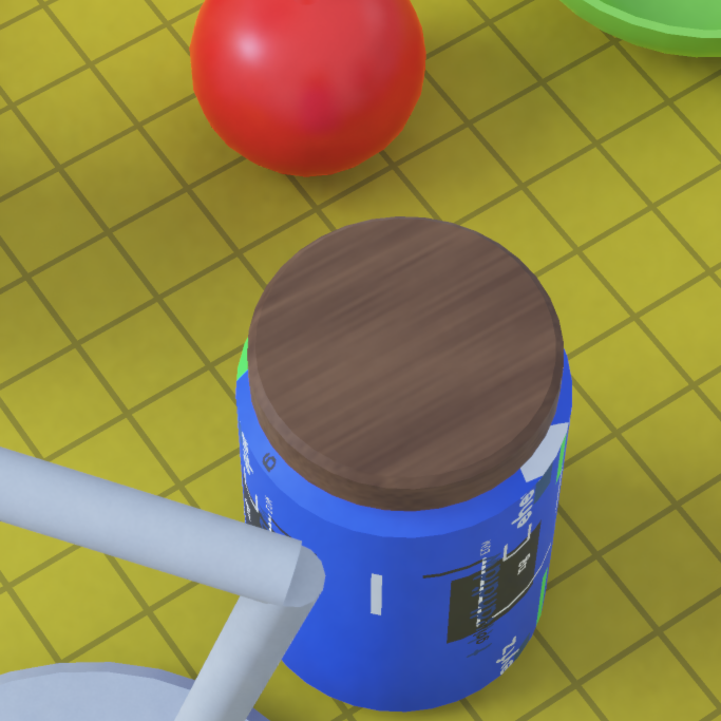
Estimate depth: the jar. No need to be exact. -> 61 centimetres
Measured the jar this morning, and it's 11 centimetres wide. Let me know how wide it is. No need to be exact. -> 11 centimetres
